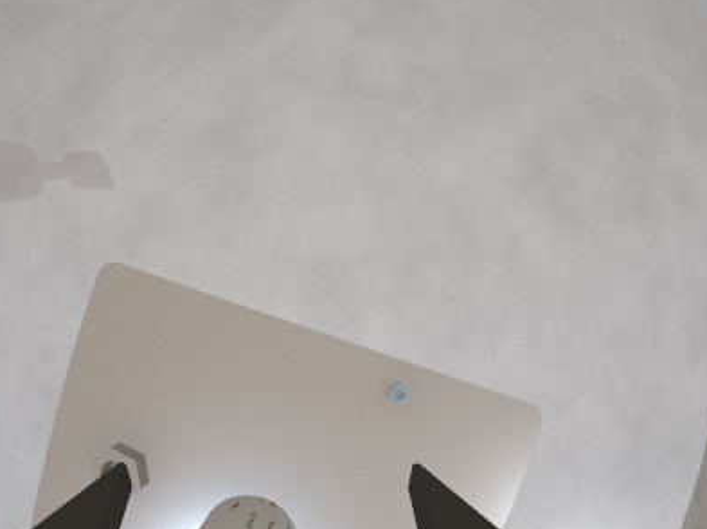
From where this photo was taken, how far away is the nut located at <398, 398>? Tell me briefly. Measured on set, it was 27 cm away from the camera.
The depth is 27 cm.
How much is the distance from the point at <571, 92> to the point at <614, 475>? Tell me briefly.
Straight line: 24.8 cm.
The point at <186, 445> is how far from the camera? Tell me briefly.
Depth: 25.8 cm.
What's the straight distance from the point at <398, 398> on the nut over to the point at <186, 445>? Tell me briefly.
I get 12.2 cm.
